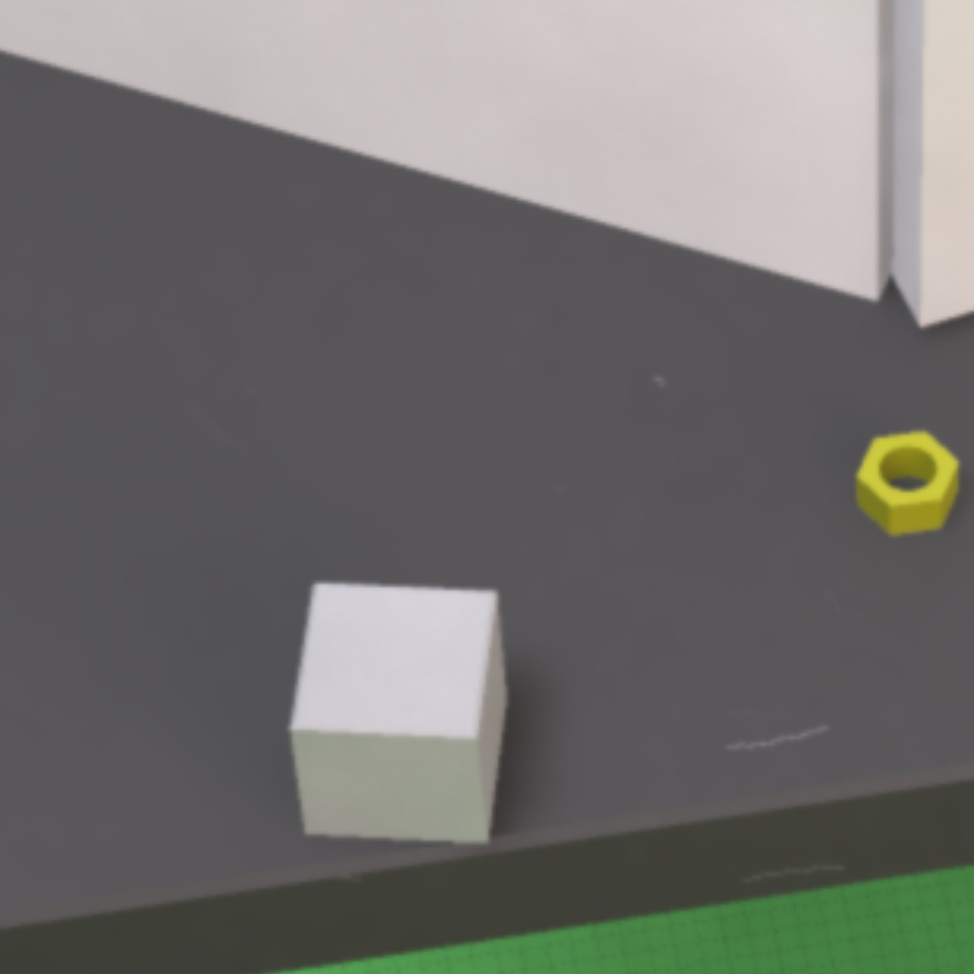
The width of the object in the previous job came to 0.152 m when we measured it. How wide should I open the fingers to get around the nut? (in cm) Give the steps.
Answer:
Distance ≈ 94.8 cm
Endpoints: (858, 483), (956, 483)
Apparent size = 956 - 858 = 98 px
Focal length ≈ 5280 px
Physical size = distance × apparent size / focal length = 94.8 × 98 / 5280 = 1.8 cm
